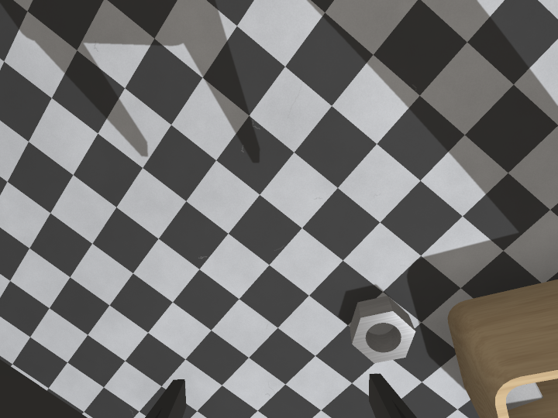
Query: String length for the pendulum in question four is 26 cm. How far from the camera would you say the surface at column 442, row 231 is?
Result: Around 25 cm.
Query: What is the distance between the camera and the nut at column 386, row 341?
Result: Depth: 27 cm.
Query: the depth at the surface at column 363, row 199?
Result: Roughly 25 cm from the viewpoint.
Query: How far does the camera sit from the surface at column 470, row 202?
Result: It's 24 cm away.
